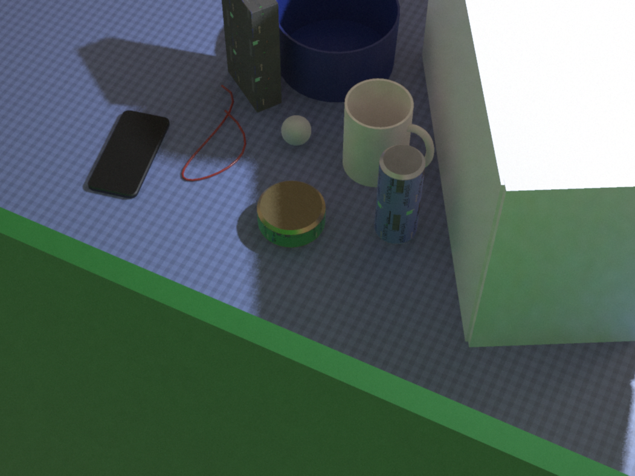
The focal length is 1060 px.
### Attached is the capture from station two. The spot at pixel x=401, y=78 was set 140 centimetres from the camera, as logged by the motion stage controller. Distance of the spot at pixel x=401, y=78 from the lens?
140 centimetres

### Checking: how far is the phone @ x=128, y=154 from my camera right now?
Approx. 131.1 centimetres

